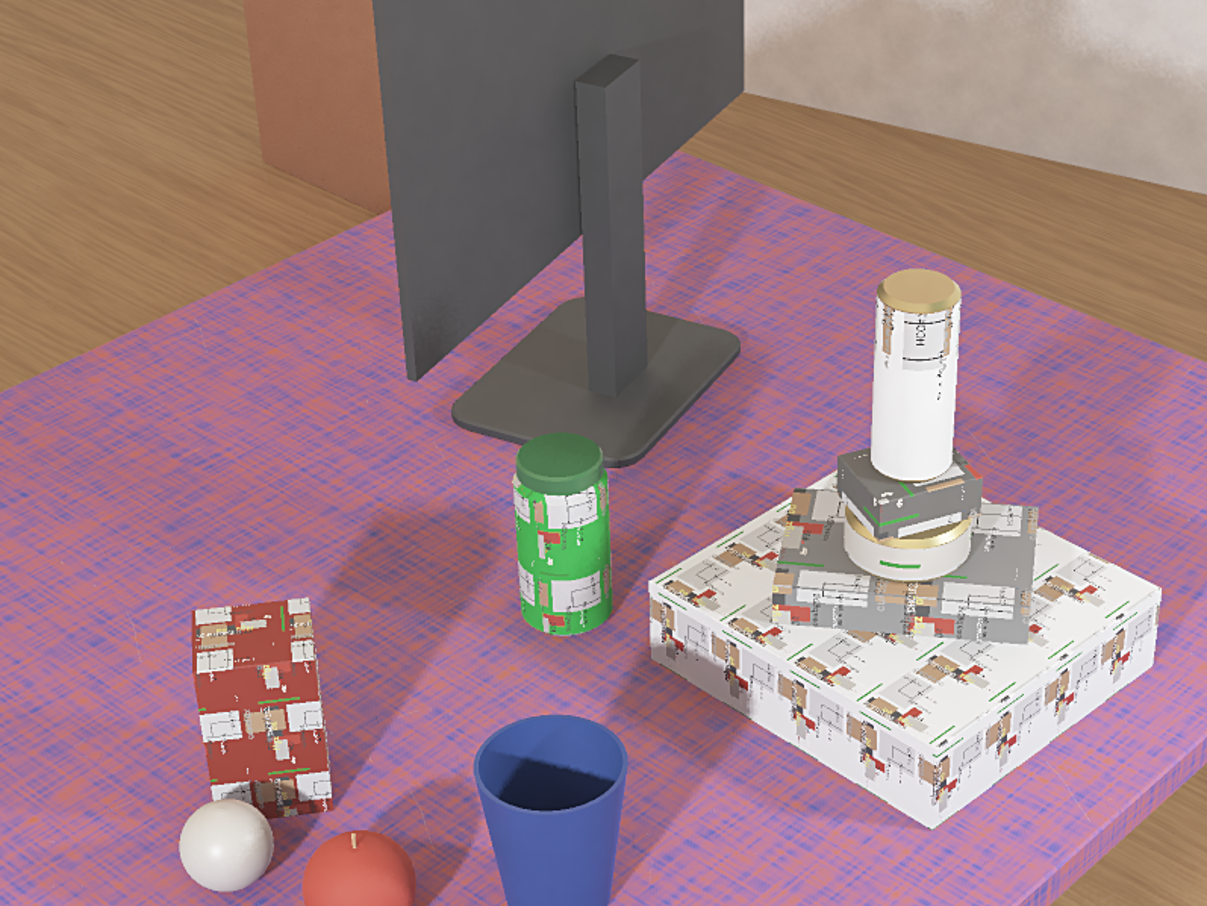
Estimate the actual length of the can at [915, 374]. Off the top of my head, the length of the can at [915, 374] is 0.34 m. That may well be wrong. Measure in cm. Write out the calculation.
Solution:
Depth ≈ 158.1 cm
Edge pixels: (908, 482), (920, 269)
Size in pixels = √((920 − 908)² + (482 − 269)²) = 213 px
Focal length ≈ 2470 px
True size = depth × size in pixels ÷ focal length = 158.1 × 213 ÷ 2470 = 13.6 cm
